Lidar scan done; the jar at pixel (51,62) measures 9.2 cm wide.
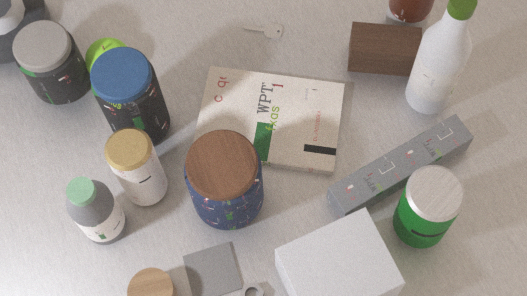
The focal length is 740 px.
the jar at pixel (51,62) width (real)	9.2 cm
